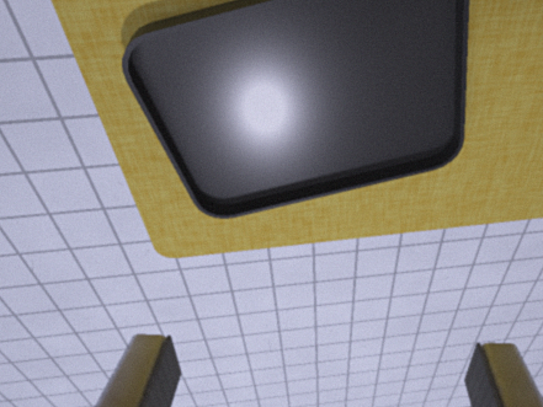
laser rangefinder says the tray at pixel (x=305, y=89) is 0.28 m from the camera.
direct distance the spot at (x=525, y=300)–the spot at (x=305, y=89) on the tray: 0.37 m
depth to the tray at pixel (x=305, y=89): 0.28 m
